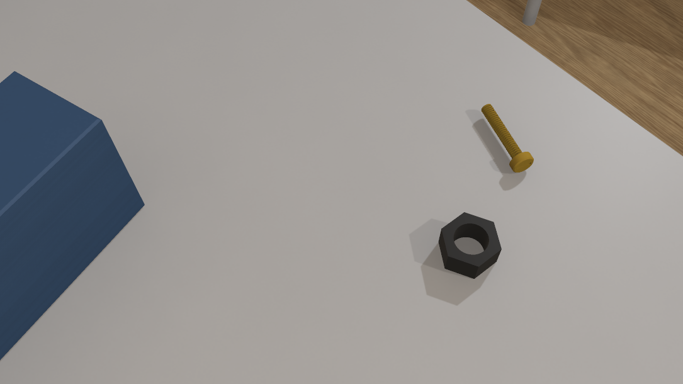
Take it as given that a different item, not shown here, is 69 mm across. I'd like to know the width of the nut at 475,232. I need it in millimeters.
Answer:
18
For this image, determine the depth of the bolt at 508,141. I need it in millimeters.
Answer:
219
